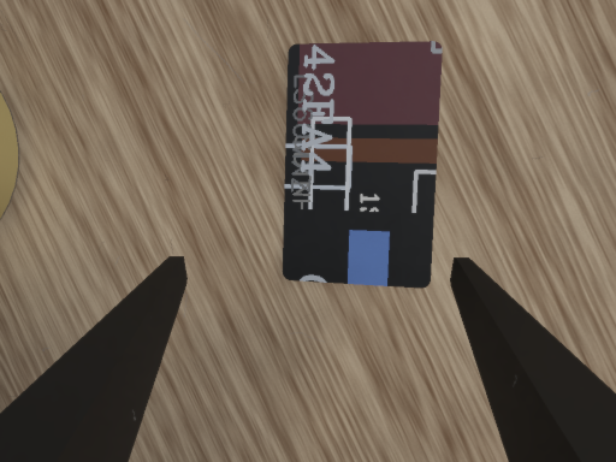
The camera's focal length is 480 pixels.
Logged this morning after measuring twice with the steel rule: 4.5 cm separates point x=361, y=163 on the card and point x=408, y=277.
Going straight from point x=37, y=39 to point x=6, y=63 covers 1.7 cm.
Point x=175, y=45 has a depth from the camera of 18.2 cm.
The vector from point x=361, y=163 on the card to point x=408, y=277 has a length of 4.5 cm.
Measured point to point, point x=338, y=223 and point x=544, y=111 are 8 cm apart.
